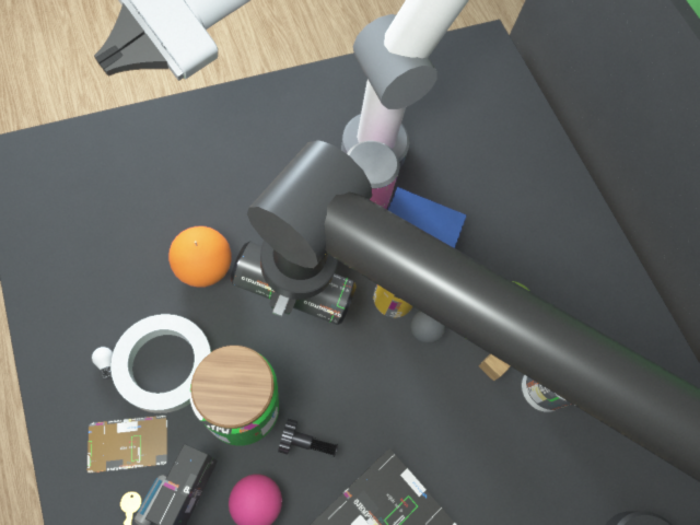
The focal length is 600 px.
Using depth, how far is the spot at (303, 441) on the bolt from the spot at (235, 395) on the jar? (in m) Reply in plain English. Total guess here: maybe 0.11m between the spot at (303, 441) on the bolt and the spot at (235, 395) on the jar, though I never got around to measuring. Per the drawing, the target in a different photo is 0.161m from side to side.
A straight line from the spot at (303, 441) on the bolt to the spot at (235, 395) on the jar would be 0.137m long.
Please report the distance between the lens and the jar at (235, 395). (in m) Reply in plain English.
The distance from the camera to the jar at (235, 395) is 0.576m.
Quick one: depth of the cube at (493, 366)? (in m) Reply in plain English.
The z-distance from the camera to the cube at (493, 366) is 0.732m.
